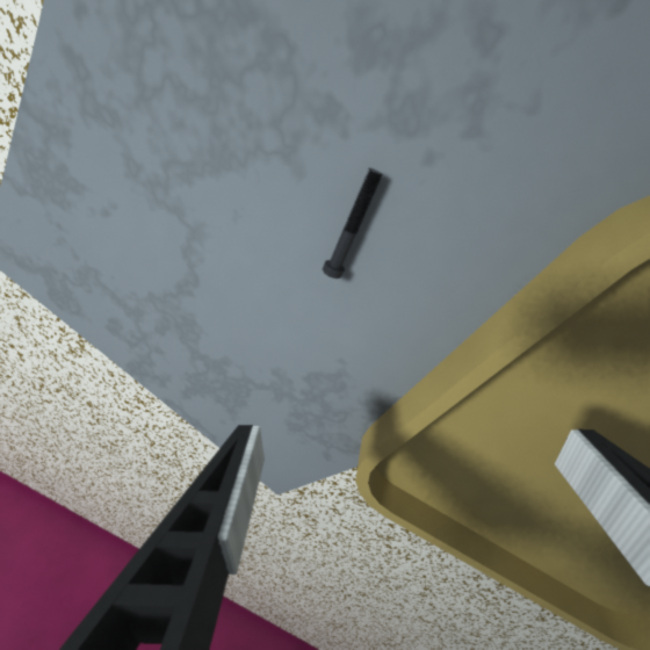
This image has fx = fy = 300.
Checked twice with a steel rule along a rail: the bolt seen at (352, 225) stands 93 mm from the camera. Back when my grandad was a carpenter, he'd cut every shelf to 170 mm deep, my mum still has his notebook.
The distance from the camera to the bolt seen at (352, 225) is 93 mm.
